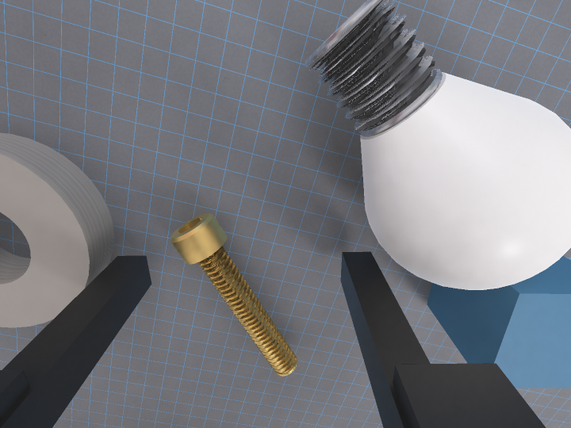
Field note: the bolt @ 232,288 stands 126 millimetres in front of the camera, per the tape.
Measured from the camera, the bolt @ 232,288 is 126 millimetres away.
